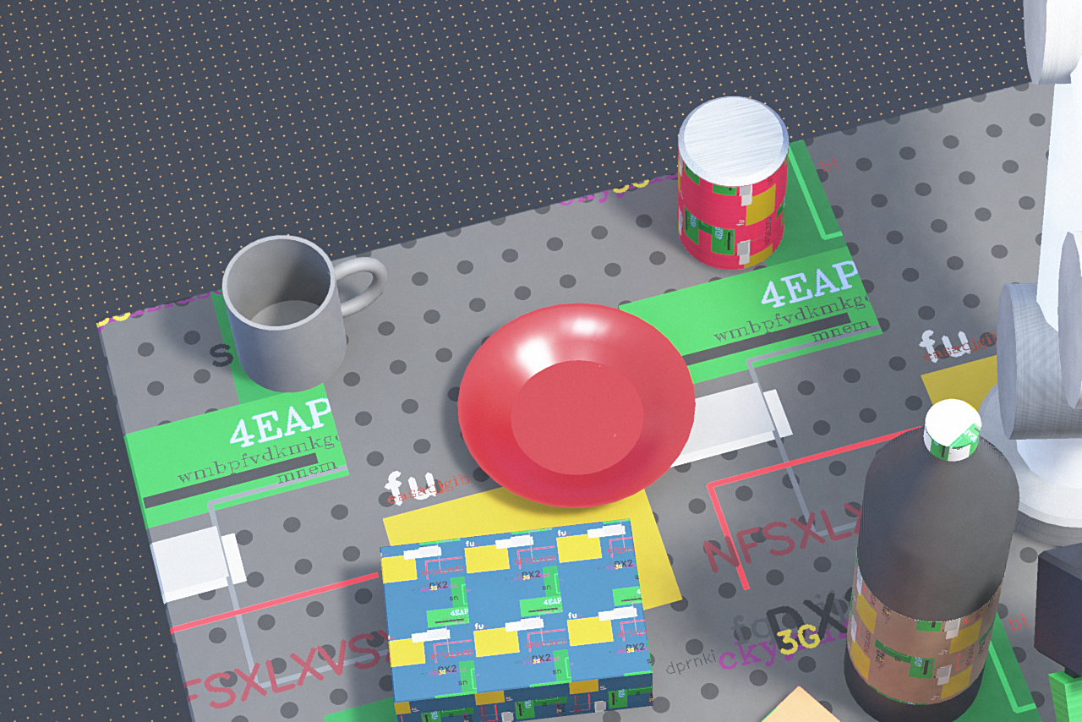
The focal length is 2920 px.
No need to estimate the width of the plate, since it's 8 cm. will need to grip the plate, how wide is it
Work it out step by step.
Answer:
Physical span = 8.0 cm (from the question)
So the width is 8.0 cm.
